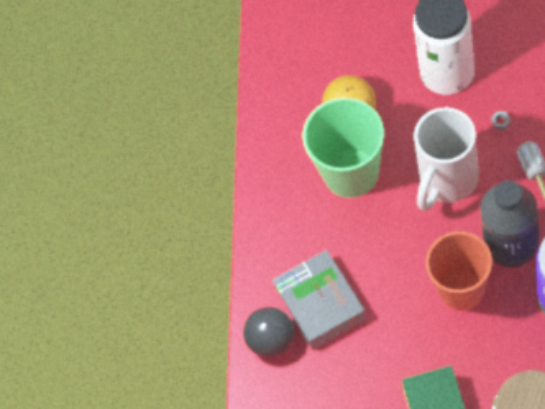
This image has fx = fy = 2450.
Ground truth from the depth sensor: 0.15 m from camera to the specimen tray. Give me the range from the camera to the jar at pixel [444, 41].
2.73 m
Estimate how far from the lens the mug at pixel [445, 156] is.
2.81 m
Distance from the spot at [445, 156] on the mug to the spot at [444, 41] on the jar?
0.15 m
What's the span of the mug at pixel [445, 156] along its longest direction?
0.11 m
